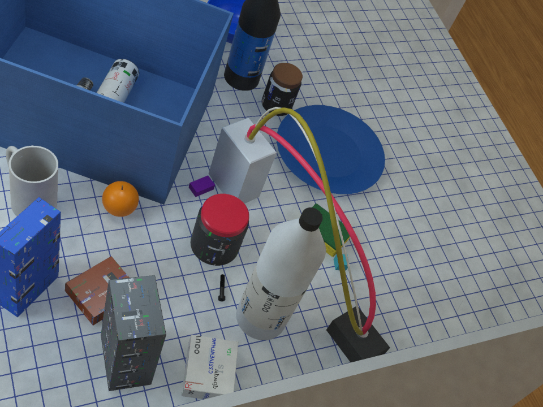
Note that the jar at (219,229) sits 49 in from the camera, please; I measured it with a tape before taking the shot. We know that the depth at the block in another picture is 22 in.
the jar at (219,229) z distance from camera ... 49 in
